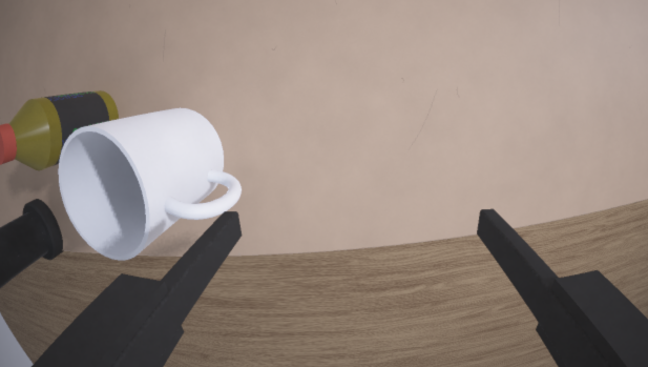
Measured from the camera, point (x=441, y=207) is 0.26 m away.
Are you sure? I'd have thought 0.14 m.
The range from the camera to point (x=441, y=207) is 0.26 m.
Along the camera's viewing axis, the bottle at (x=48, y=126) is 0.18 m out.
